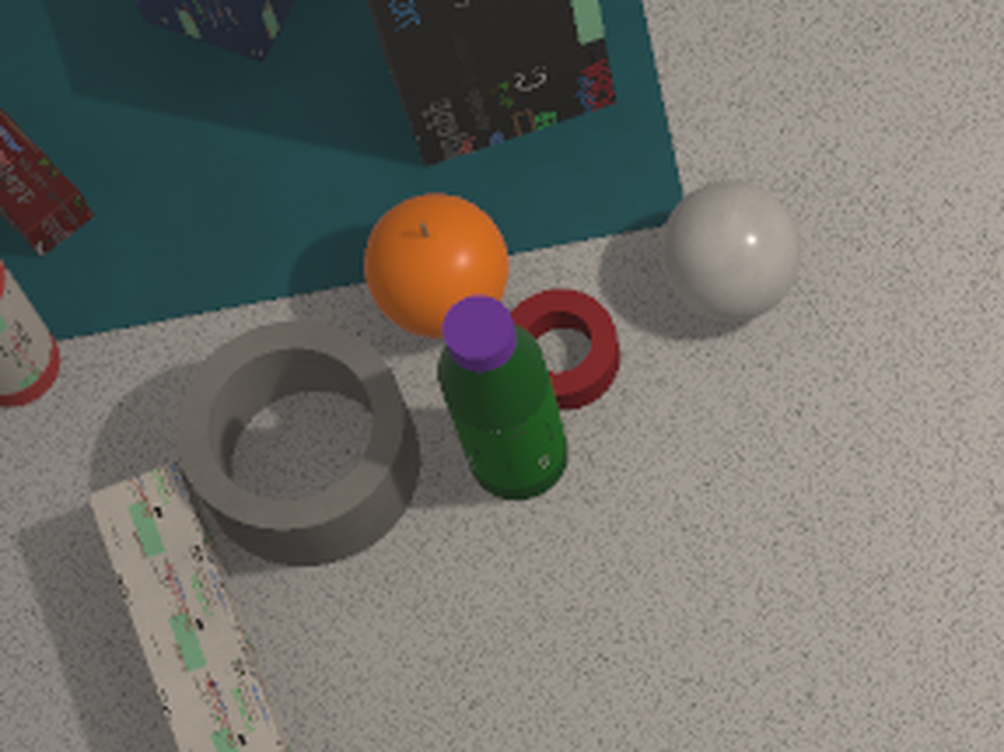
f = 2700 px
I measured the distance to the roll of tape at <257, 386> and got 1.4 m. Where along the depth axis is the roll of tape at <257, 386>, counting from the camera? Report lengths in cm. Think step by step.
Depth ≈ 140.0 cm (your figure)
No estimate is needed, so the answer is 140.0 cm.
